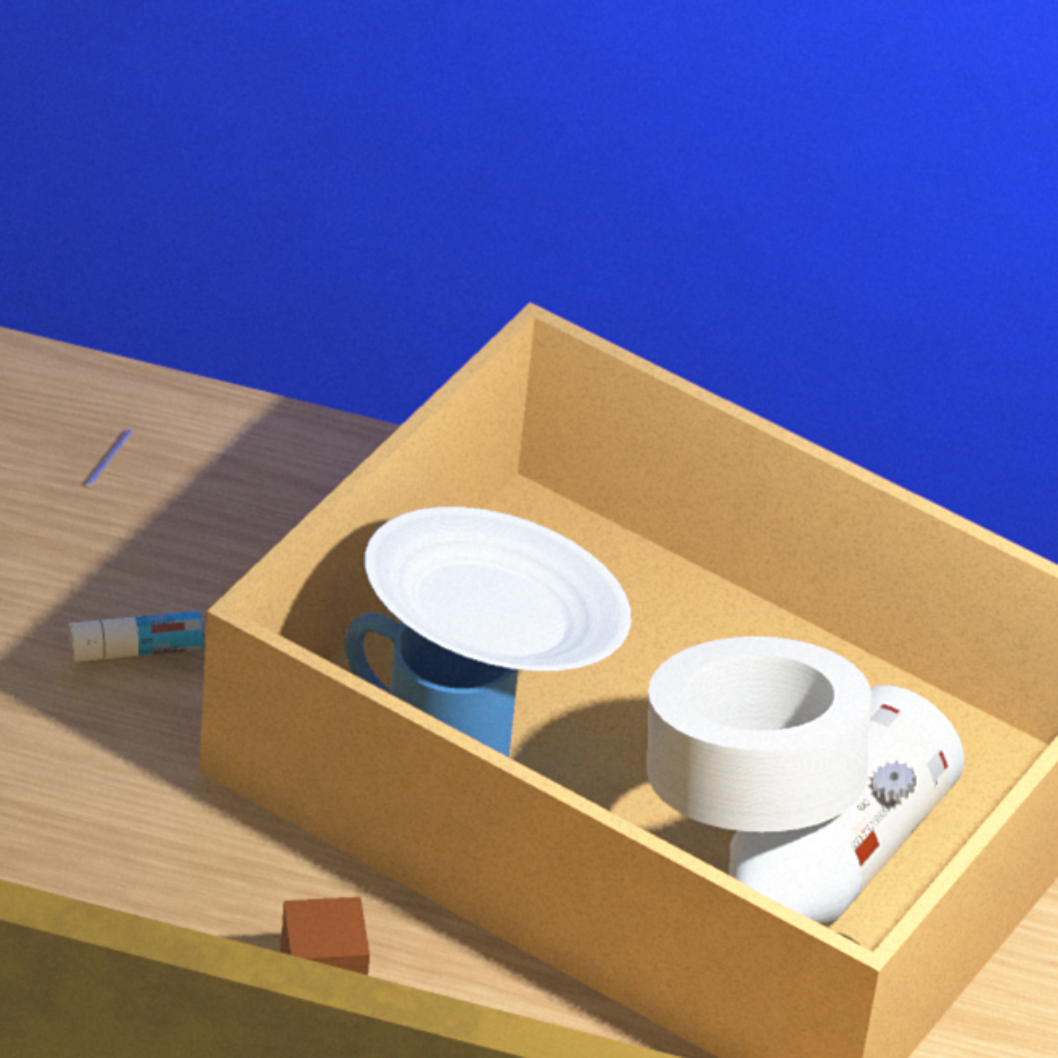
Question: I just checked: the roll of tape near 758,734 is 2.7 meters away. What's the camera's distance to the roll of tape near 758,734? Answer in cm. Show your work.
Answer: Distance from the camera: about 270.0 cm, as given
No estimate is needed, so the answer is 270.0 cm.
